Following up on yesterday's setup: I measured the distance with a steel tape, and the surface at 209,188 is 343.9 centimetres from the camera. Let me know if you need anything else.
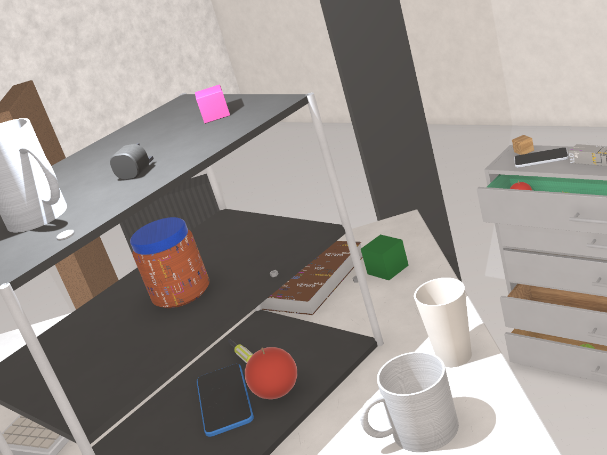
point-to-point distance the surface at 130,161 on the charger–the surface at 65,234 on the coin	12 centimetres
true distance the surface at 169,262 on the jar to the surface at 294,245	16.9 centimetres
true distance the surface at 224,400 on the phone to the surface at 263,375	8.3 centimetres
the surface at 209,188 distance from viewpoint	343.9 centimetres
